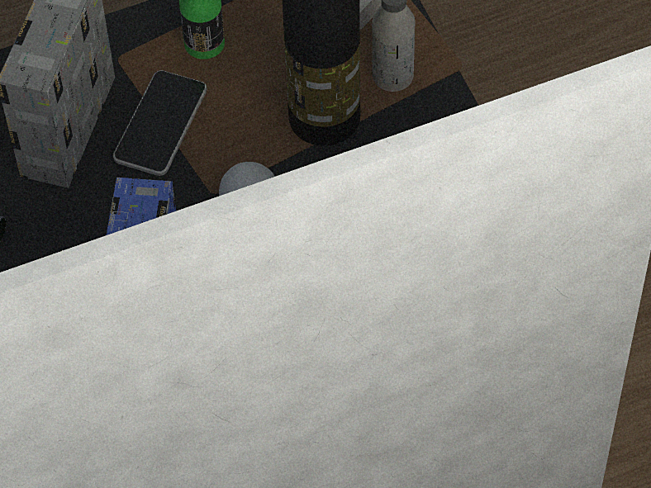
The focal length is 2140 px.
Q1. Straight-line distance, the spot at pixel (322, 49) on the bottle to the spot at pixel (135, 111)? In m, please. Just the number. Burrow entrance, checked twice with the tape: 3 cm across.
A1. 0.3

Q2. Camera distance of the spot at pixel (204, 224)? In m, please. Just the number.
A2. 1.87

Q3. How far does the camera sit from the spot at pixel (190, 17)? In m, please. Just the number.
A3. 2.61

